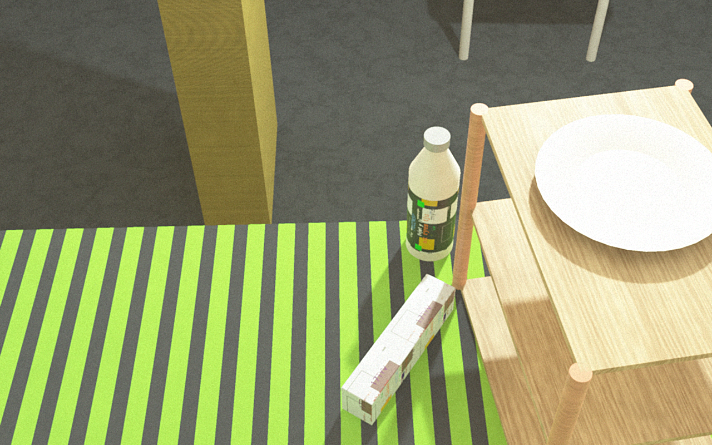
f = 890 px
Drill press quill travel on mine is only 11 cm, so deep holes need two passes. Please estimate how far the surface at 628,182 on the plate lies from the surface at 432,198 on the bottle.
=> 28.2 cm or so.
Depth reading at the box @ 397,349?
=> The camera is 100.4 cm from the box @ 397,349.
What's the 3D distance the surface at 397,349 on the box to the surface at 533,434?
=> Estimated: 17.4 cm.
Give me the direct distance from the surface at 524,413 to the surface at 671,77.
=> Around 189.3 cm.
